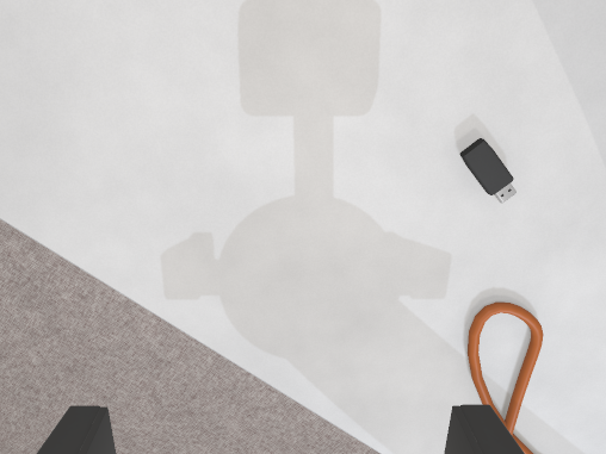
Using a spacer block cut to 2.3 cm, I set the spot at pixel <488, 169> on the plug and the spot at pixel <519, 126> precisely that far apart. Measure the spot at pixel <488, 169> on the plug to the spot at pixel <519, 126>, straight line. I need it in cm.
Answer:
2.3 cm.
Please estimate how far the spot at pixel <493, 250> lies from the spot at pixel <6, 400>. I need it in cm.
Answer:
About 148.3 cm.
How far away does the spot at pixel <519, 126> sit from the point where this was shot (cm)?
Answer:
About 20.1 cm.
